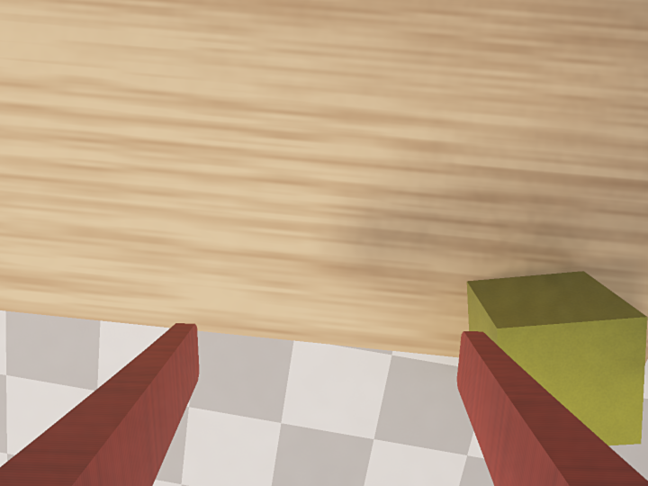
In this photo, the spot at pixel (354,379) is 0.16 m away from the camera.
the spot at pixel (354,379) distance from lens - 0.16 m
